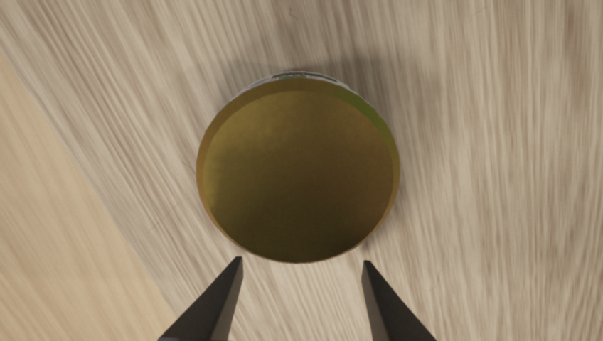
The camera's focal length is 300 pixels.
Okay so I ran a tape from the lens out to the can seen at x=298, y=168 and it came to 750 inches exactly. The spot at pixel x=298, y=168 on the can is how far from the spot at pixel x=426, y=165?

3 inches

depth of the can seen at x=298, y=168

About 4.7 inches, going by the photo. Is 750 inches a typo?

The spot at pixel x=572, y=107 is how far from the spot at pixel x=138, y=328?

11.1 inches

